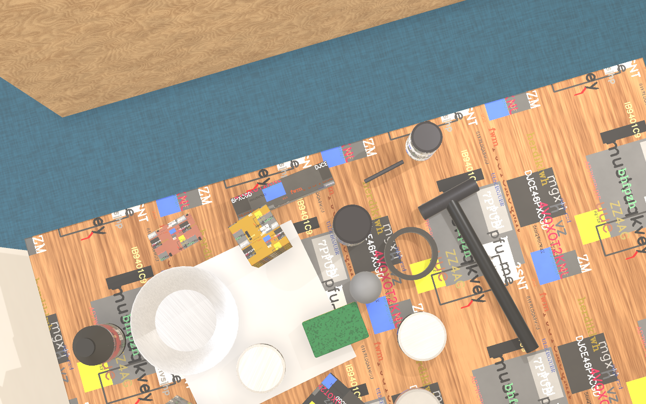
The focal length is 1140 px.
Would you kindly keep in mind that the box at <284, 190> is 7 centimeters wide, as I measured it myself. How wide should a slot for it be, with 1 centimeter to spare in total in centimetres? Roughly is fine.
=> 8 centimeters
